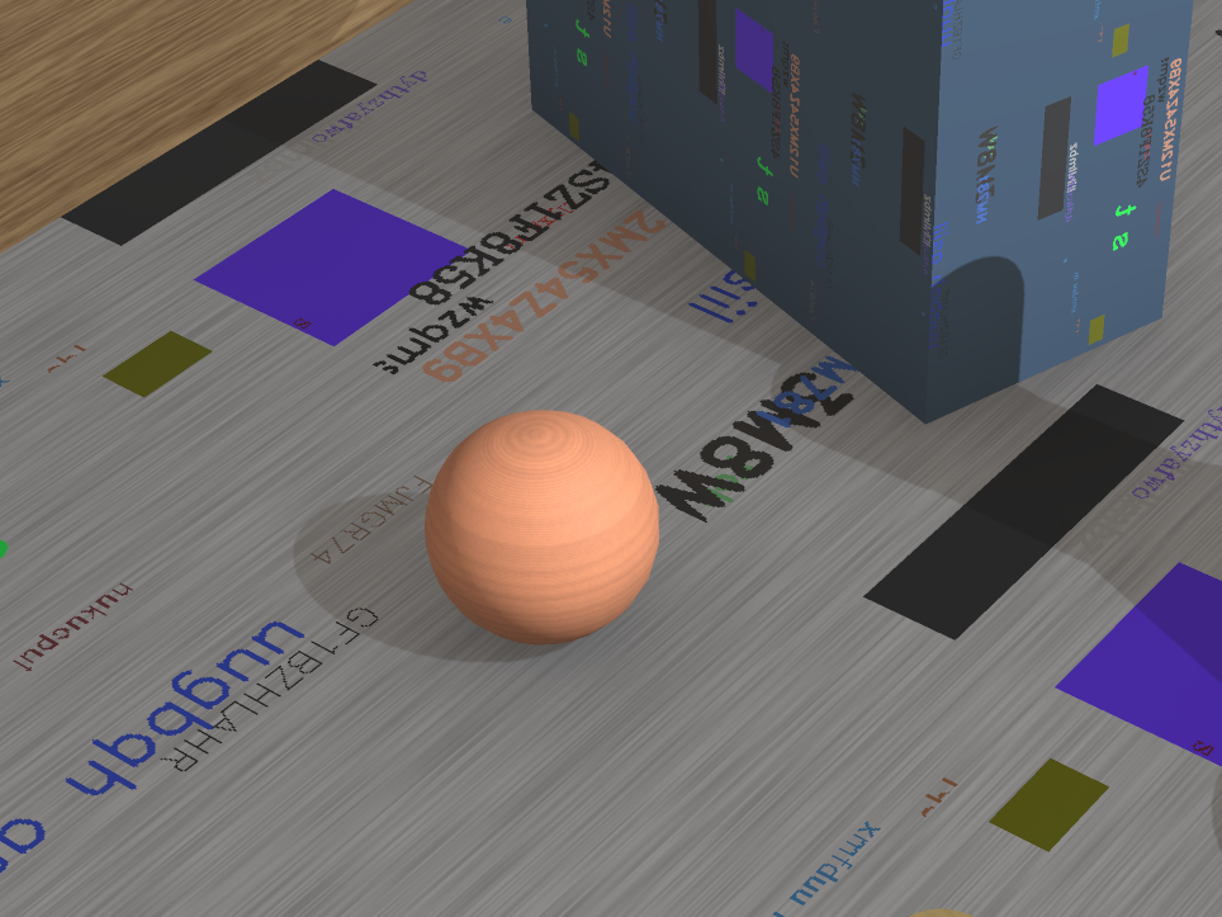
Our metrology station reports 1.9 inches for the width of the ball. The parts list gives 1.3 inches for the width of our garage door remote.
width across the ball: 1.9 inches
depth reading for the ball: 25.1 inches
